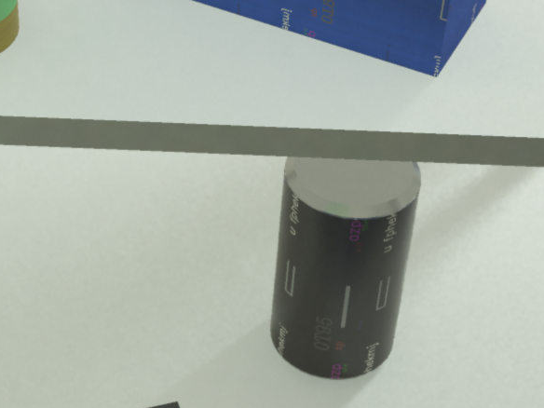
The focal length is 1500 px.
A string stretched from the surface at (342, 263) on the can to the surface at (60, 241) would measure 0.199 meters.
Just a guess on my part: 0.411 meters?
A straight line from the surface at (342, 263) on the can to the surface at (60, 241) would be 0.199 meters long.
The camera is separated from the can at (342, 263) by 0.724 meters.
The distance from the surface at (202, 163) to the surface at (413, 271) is 0.148 meters.
